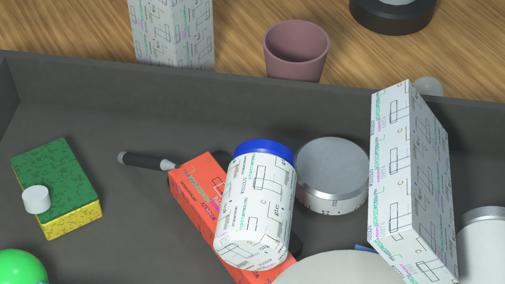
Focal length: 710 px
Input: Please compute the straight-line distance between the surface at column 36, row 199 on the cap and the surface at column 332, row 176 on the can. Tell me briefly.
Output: Just about 293 mm.
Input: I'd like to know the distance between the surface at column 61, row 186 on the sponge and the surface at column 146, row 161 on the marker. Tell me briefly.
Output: They're about 89 mm apart.
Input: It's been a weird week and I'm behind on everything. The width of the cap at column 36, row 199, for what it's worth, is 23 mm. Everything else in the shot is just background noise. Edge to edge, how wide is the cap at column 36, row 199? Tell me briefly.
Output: 23 mm
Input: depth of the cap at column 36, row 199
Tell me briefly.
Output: It's 650 mm away.
